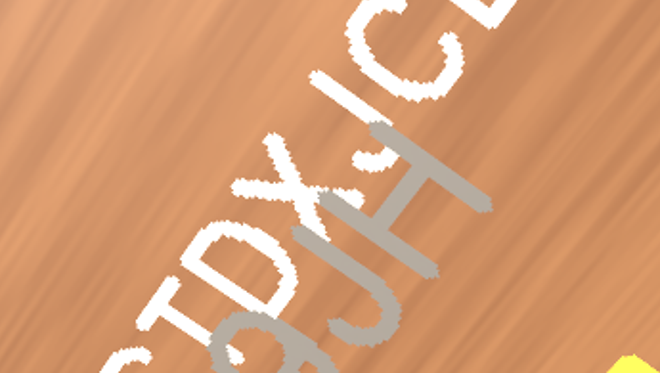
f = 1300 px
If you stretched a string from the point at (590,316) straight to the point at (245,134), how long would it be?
~0.036 m
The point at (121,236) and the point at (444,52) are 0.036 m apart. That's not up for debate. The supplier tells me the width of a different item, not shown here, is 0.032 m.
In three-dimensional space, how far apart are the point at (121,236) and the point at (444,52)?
0.036 m
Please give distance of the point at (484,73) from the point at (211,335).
Straight line: 0.038 m.
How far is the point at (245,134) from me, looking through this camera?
0.121 m.
